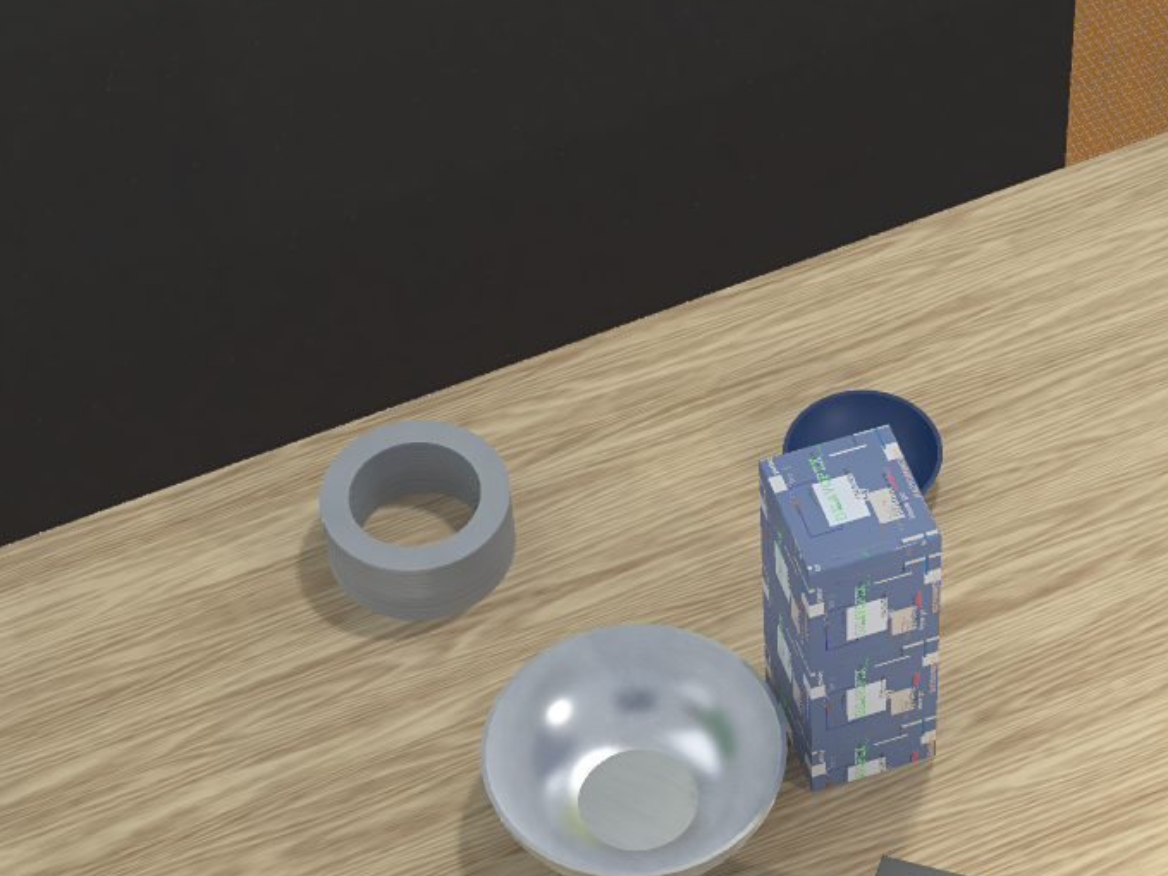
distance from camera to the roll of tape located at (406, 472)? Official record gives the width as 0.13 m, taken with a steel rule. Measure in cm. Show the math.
Physical span ≈ 13.0 cm (as stated)
Opposite edges: (324, 531), (512, 508)
Apparent span = sqrt((512 - 324)^2 + (531 - 508)^2) = 189 px
Focal length ≈ 3910 px
Distance = focal length * physical span / apparent span = 3910 * 13.0 / 189 = 268.9 cm
